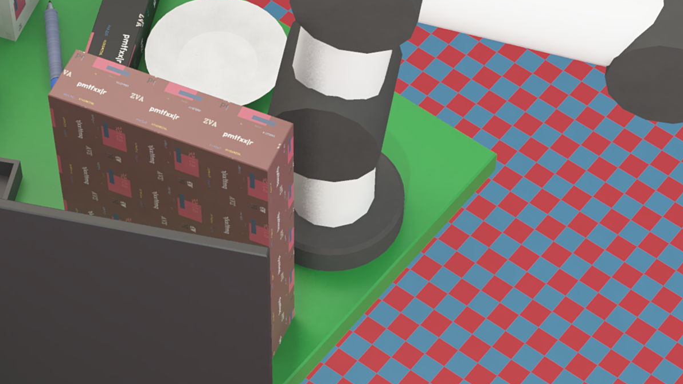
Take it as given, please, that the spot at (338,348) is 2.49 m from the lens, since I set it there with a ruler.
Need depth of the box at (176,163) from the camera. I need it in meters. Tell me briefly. 1.51 m from the camera.
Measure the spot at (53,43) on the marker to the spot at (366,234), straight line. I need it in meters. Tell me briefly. Straight line: 0.31 m.
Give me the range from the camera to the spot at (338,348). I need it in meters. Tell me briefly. I'll go with the given 2.49 m.
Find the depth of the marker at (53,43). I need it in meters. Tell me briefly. It's 1.82 m away.
